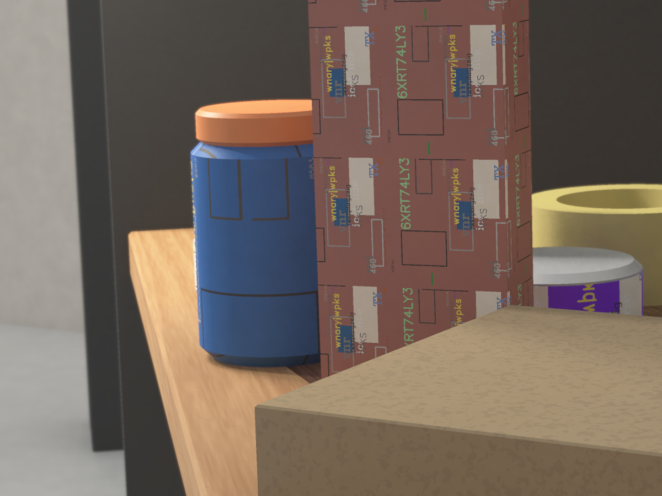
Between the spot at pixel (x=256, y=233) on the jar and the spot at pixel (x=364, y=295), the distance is 3.4 inches.
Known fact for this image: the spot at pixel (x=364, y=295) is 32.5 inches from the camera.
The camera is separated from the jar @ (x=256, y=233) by 35.1 inches.
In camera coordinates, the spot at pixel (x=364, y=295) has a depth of 32.5 inches.
